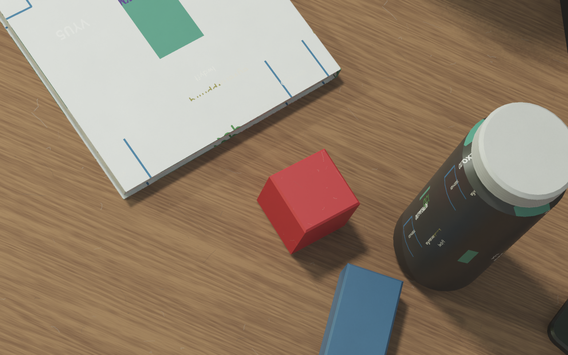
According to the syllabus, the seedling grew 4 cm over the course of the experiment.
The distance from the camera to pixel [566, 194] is 88 cm.
